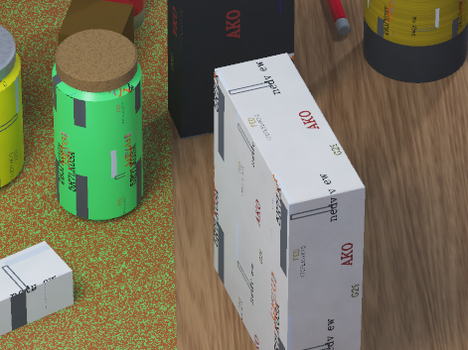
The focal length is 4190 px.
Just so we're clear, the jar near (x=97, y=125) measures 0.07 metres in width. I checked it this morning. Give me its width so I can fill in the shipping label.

No need to estimate: it's 0.07 metres.

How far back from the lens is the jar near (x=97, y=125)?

The depth is 3.34 metres.

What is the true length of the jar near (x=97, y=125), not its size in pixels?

0.16 metres end to end.

